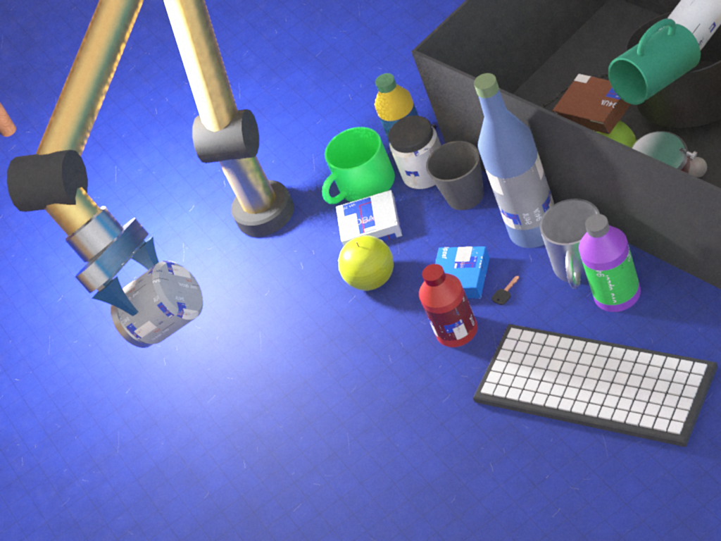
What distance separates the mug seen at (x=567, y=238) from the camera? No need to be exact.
8 ft.

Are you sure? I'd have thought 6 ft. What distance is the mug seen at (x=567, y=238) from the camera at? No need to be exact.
8 ft.

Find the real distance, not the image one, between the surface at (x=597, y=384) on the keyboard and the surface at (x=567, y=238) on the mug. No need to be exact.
1 ft.

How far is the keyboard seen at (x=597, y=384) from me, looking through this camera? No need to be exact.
7 ft.

